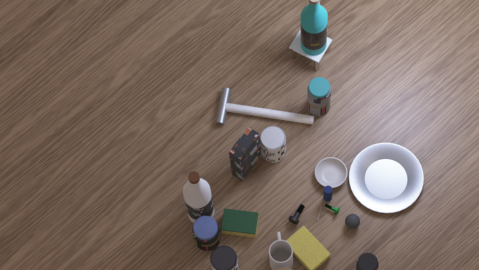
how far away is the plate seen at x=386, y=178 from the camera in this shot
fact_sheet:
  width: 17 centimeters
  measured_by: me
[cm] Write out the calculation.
Physical size ≈ 17.0 cm (from the question)
Endpoints: (349, 178), (423, 178)
Apparent size = 423 − 349 = 74 px
Focal length ≈ 1450 px
Distance = focal length × physical size ÷ apparent size = 1450 × 17.0 ÷ 74 = 333.1 cm
